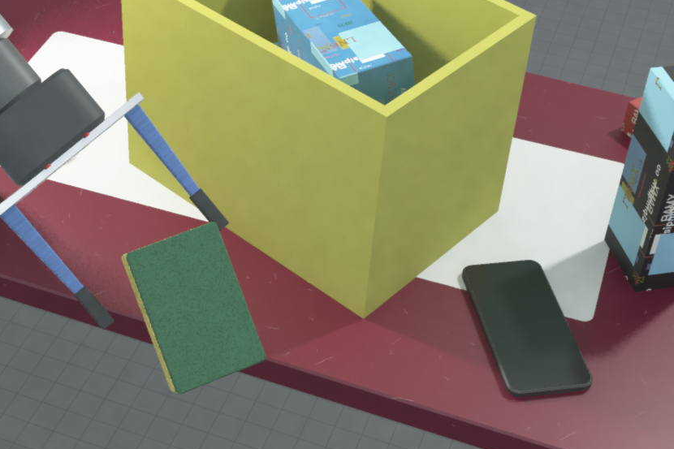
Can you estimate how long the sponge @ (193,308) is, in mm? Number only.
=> 103
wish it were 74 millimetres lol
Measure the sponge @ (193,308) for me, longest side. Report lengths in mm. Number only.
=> 103
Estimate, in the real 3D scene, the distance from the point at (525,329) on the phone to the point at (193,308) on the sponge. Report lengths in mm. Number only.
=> 354
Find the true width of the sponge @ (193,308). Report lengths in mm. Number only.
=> 70
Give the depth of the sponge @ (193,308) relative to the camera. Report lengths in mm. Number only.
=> 911
